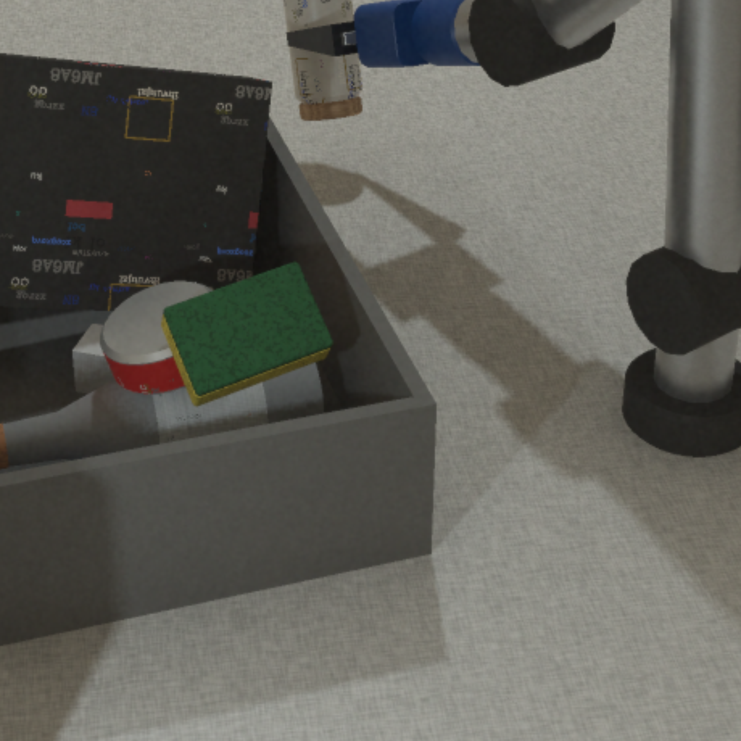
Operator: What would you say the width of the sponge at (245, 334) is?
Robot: About 6.6 centimeters.
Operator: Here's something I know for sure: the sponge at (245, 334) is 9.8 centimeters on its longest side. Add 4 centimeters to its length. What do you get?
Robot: 13.8 centimeters.
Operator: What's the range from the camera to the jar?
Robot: About 147.6 centimeters.
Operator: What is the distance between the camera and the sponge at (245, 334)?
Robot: About 110.5 centimeters.
